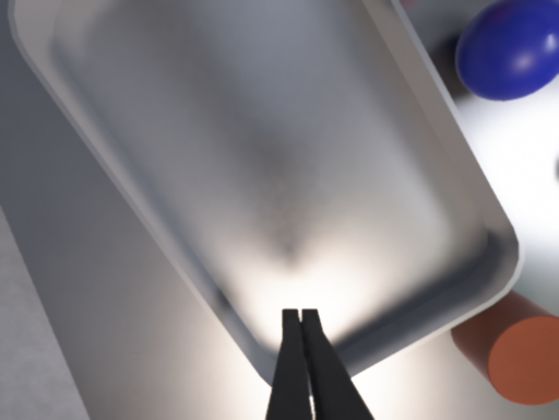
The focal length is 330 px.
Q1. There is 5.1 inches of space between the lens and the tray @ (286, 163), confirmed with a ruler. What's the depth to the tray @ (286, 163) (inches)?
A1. 5.1 inches

